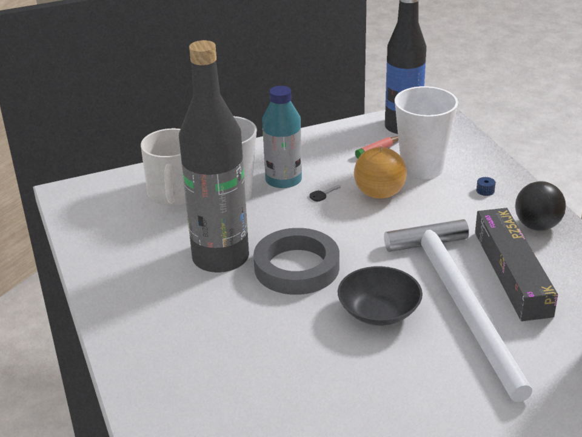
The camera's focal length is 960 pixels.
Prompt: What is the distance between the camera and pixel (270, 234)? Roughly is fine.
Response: 127 cm

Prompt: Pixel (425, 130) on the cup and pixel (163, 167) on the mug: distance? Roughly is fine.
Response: 37 cm

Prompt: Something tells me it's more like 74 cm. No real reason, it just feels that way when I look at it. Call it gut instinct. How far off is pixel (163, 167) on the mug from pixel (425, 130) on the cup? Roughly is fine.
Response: 37 cm

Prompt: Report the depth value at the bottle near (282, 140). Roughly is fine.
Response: 136 cm

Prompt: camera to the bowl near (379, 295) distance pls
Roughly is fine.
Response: 119 cm

